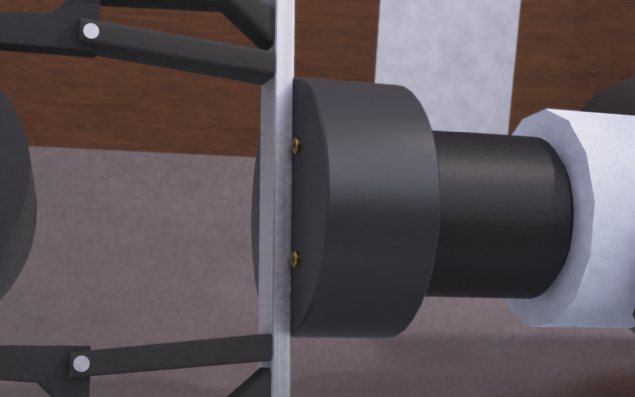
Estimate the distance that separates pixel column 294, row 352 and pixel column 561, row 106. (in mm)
3583
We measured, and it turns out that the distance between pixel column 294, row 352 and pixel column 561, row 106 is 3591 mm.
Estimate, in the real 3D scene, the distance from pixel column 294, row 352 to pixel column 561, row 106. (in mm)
3591
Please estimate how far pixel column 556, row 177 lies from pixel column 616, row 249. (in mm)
29
